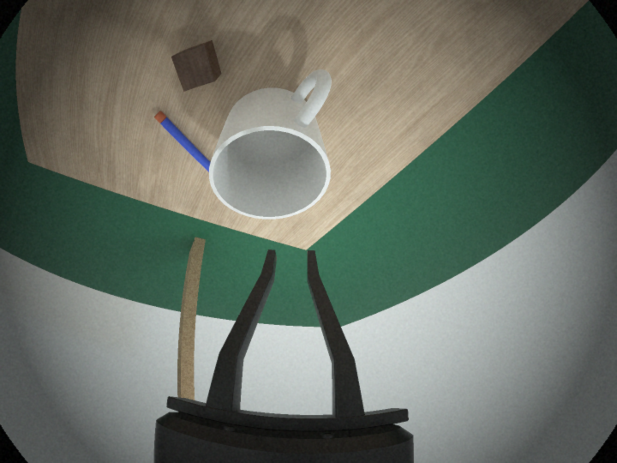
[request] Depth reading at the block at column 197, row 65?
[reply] 11.8cm
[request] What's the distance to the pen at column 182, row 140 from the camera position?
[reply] 18.4cm
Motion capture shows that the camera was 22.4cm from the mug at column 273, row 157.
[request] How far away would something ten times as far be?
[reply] 224cm
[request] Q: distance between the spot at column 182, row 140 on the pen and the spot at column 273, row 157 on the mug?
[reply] 9.6cm
